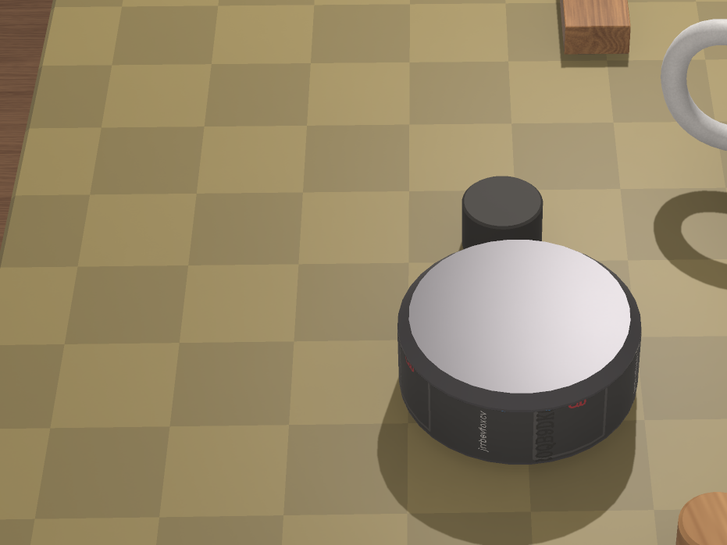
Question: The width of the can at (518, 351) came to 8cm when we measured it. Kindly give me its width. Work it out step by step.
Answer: True size = 8.0 cm (as stated)
There's nothing to calculate: the width is 8.0 cm.
